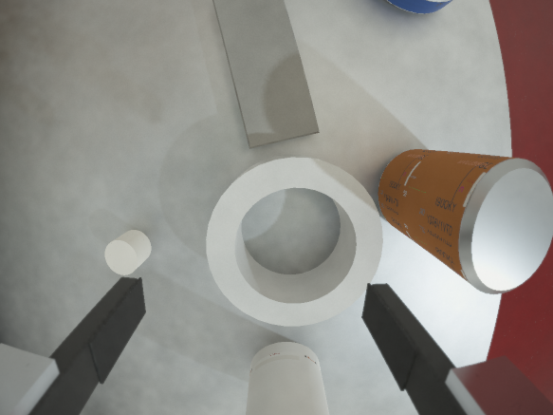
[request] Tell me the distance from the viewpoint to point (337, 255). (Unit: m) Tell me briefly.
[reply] That's 0.231 metres.
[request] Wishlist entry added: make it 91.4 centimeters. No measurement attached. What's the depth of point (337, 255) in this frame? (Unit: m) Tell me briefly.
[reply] 0.231 metres.
